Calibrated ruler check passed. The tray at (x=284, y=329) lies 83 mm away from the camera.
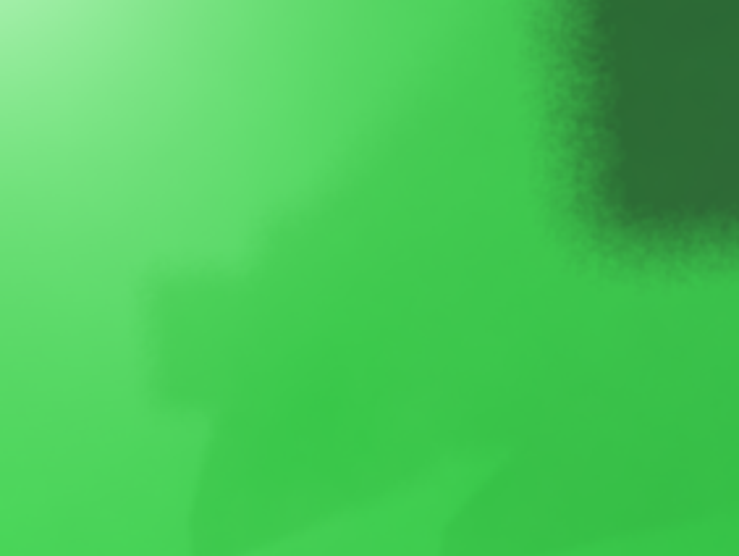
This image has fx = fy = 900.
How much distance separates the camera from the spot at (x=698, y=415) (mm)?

88 mm.

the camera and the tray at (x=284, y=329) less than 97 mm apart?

Yes.

